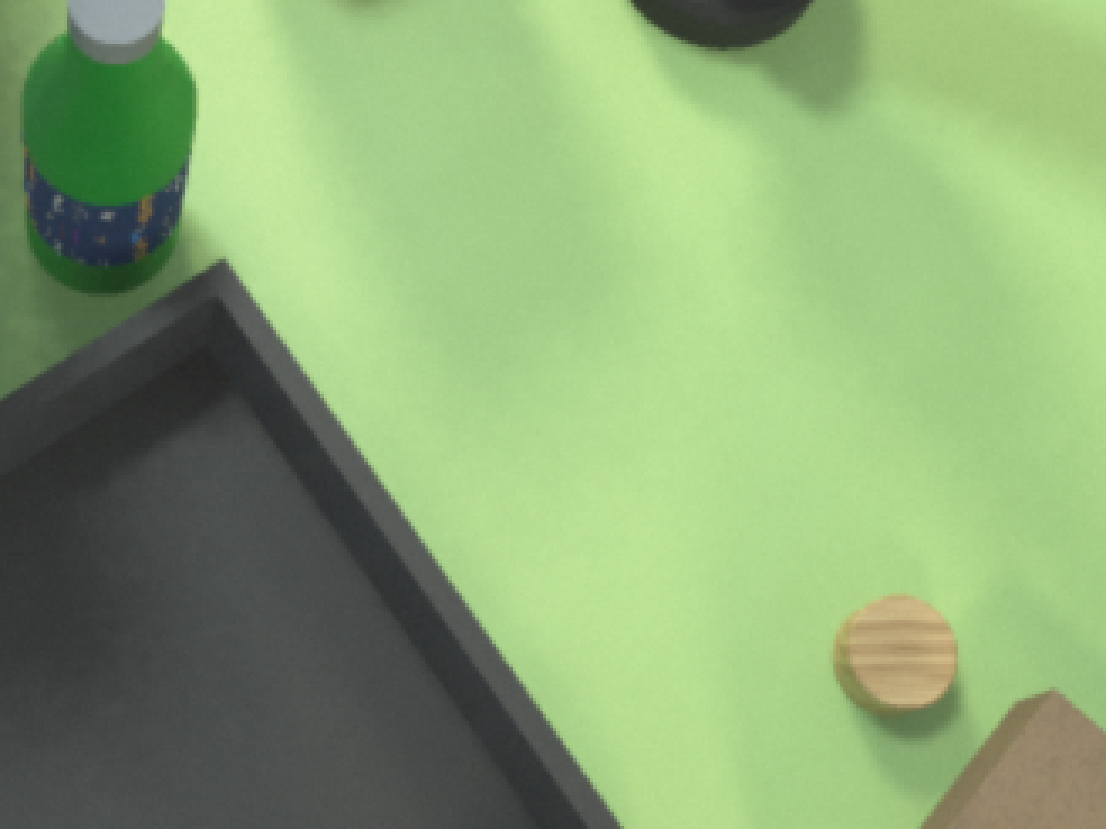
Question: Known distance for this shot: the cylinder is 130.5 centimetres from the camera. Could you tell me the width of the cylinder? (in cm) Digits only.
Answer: 6.3

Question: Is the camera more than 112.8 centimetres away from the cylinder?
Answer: Yes.

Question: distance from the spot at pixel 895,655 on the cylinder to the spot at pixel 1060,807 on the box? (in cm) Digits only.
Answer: 10.7

